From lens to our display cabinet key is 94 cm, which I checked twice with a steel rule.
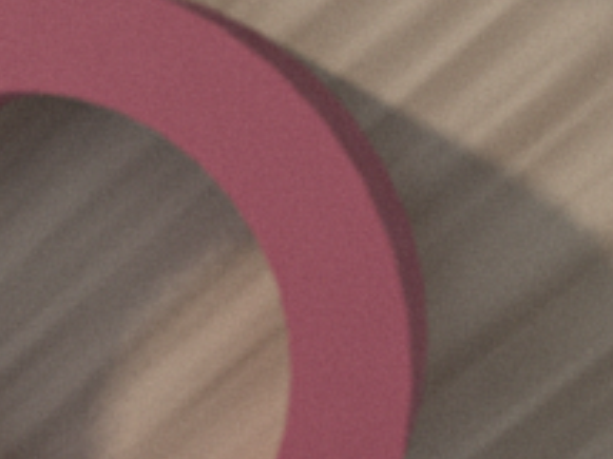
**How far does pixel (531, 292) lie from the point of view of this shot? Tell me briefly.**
Relative to the camera, pixel (531, 292) sits at a depth of 18.3 cm.

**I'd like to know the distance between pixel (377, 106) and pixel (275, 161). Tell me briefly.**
Between pixel (377, 106) and pixel (275, 161), the distance is 2.7 cm.

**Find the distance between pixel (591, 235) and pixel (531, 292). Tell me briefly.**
Straight-line distance, pixel (591, 235) to pixel (531, 292): 1.2 cm.

